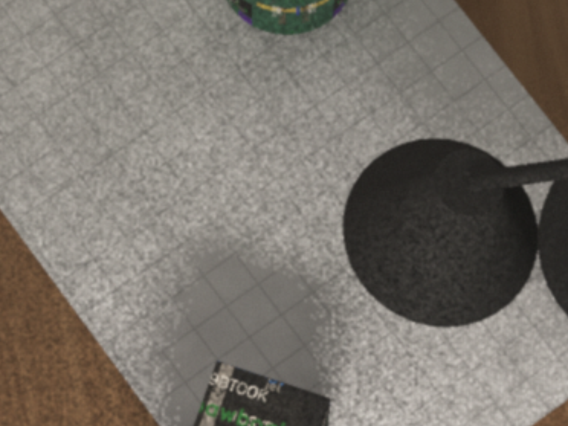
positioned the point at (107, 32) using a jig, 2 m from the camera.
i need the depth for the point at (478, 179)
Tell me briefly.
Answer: Depth: 1.73 m.
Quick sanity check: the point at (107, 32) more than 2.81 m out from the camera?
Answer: No.
